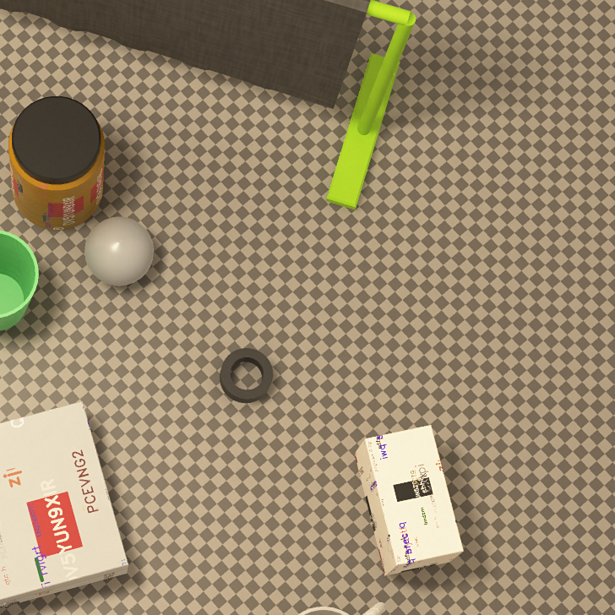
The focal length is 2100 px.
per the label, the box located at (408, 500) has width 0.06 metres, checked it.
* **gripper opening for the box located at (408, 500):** 0.06 metres.
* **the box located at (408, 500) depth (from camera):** 1.48 metres.
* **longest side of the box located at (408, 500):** 0.1 metres.
